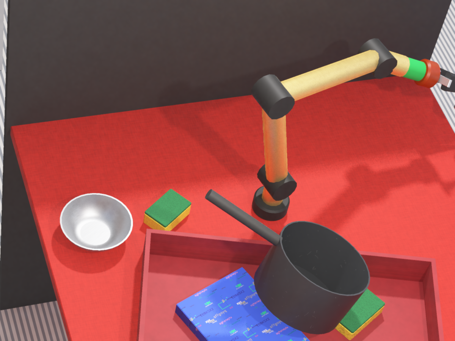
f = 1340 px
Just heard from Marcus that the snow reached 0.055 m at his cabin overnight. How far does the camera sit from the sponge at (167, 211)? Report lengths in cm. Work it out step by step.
Actual size: about 9.5 cm
Edges: (150, 227), (183, 197)
Size in the image = sqrt((183 - 150)^2 + (227 - 197)^2) = 45 px
Depth = focal length * actual size / size in the image = 1340 * 9.5 / 45 = 282.9 cm
